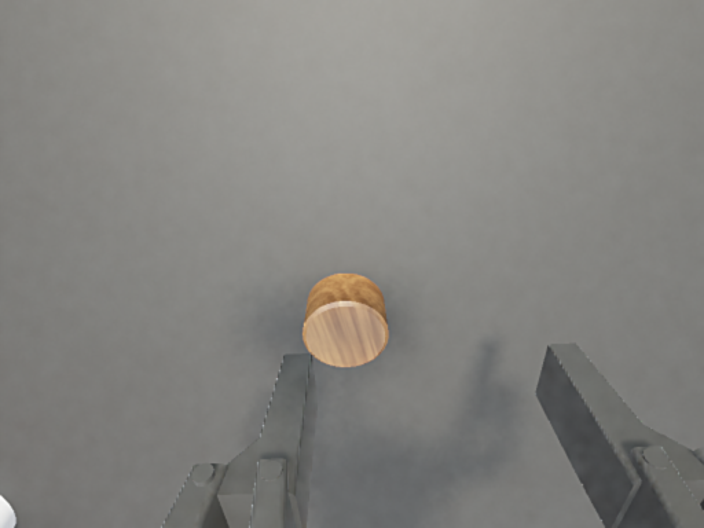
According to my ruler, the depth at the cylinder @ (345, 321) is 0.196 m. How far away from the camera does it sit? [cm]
19.6
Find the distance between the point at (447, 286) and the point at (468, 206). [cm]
4.8
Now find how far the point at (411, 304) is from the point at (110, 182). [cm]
16.6
